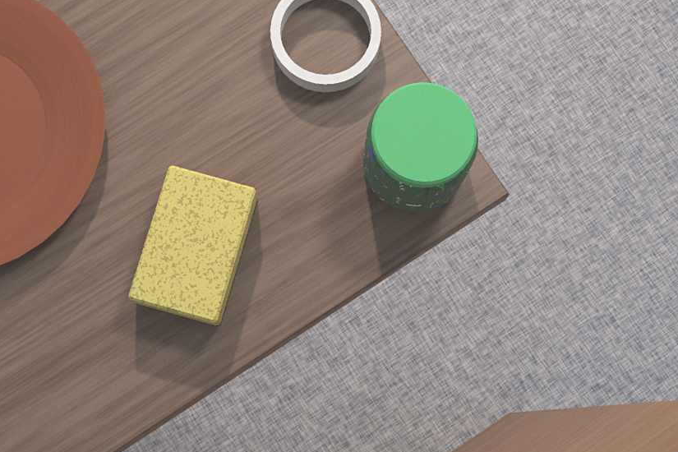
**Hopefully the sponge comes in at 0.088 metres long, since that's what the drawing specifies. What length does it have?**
About 0.113 metres, I think.

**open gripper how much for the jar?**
Somewhere near 0.082 metres.

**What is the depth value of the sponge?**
0.925 metres or so.

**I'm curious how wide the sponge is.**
Probably around 0.075 metres.

